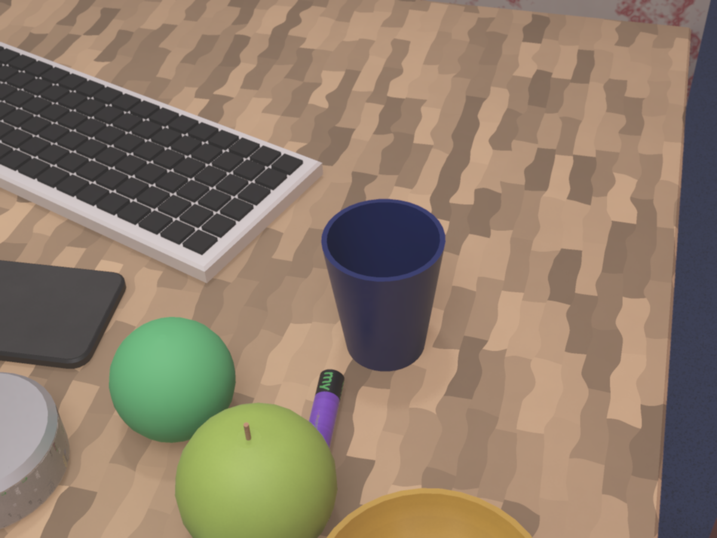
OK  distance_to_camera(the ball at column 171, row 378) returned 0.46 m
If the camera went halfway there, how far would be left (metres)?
0.23 m

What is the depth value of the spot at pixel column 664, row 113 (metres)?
0.692 m

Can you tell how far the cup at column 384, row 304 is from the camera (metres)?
0.485 m

